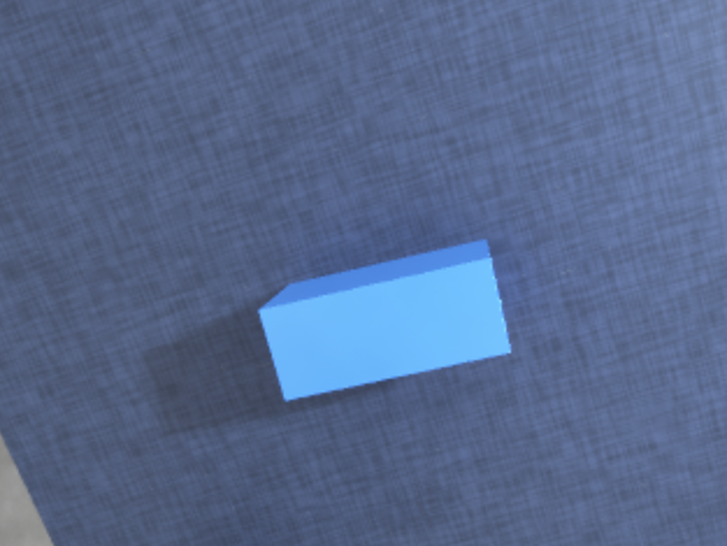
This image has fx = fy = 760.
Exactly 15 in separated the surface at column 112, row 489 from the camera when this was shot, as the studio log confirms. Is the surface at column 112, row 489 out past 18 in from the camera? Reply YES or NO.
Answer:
NO
